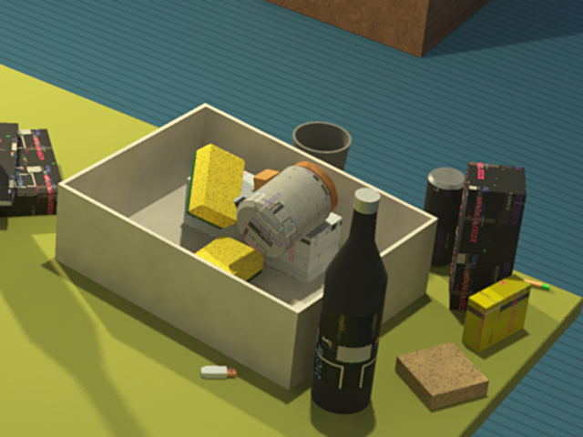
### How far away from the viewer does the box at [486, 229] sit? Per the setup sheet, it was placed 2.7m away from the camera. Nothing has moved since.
2.7m.

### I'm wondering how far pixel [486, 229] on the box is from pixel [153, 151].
~0.44m.

